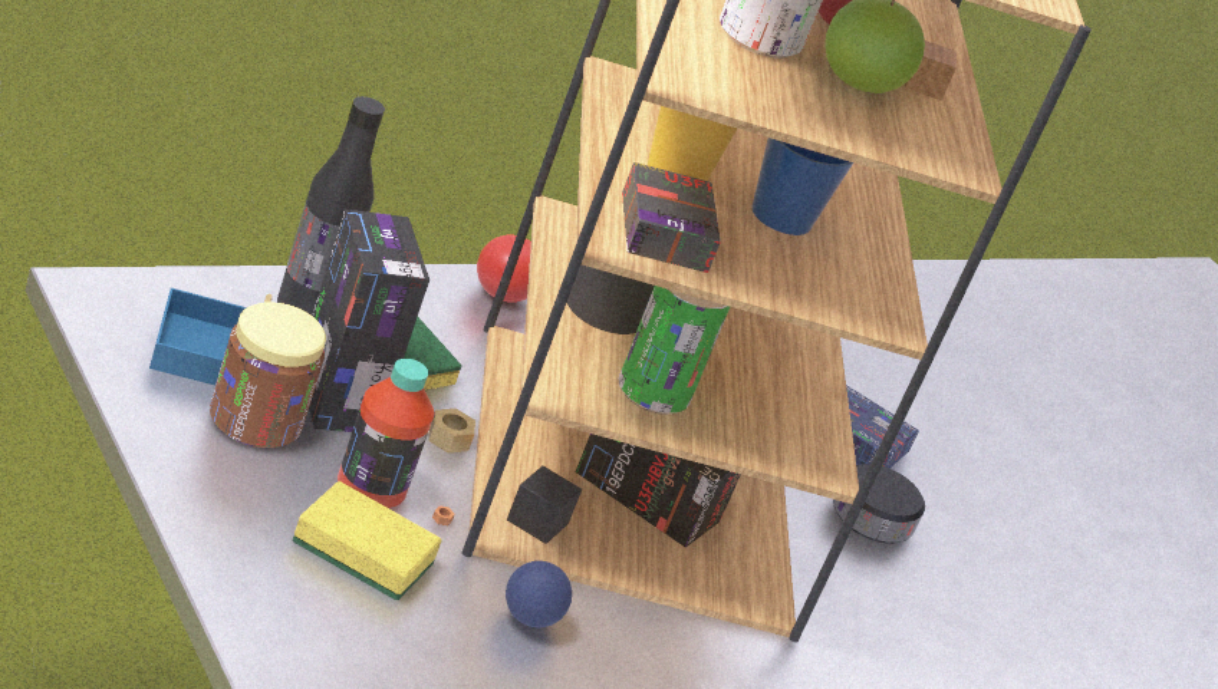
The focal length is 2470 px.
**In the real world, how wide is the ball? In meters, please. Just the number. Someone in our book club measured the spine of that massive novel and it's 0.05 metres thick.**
0.05

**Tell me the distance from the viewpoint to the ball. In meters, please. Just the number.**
2.07

